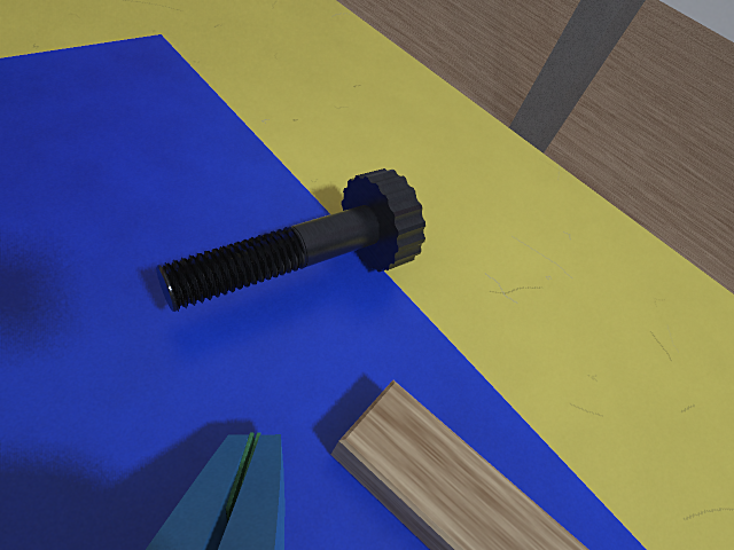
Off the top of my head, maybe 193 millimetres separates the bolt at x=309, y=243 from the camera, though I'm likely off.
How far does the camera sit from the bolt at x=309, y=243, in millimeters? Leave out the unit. 162
